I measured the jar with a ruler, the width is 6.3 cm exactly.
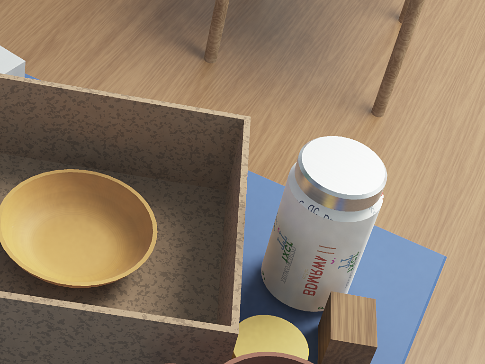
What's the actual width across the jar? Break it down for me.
True span ≈ 6.3 cm (your figure)
No estimate is needed, so the answer is 6.3 cm.
